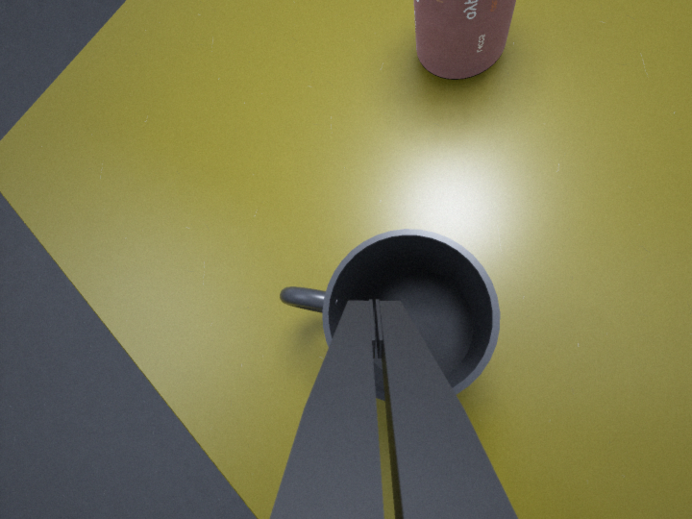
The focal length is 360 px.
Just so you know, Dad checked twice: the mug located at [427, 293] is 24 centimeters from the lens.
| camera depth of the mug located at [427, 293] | 24 centimeters |
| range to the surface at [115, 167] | 33 centimeters |
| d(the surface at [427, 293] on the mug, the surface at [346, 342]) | 14 centimeters |
